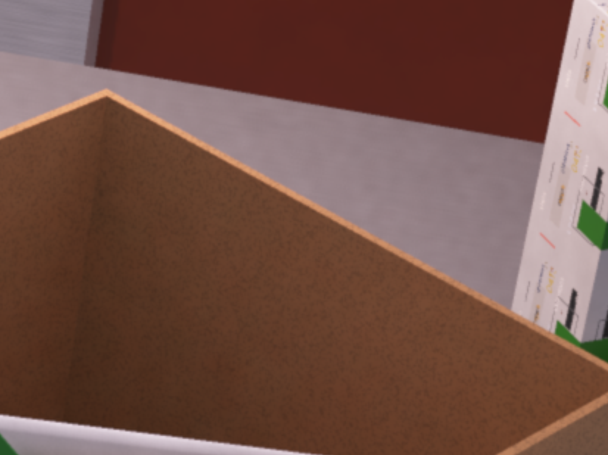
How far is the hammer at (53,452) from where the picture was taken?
Maybe 145 cm.

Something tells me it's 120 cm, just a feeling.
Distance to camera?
The hammer at (53,452) sits about 145 cm away.

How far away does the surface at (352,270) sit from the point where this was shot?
161 cm, roughly.

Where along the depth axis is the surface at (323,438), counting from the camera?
Estimated at 165 cm.

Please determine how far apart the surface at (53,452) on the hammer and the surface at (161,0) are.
Approximately 167 cm.

